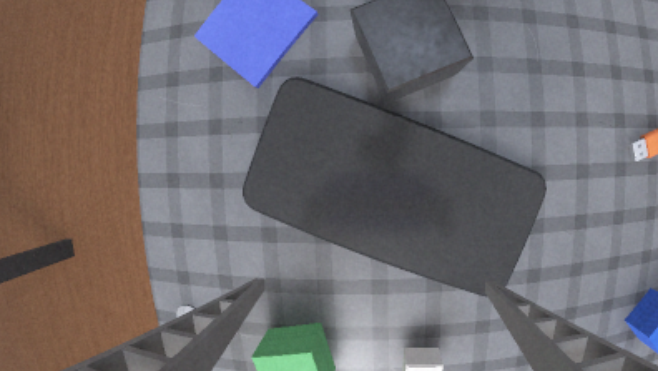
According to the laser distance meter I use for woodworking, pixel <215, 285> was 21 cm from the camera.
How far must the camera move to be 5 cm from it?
16 cm
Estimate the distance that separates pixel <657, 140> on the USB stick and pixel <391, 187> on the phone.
approximately 17.7 cm
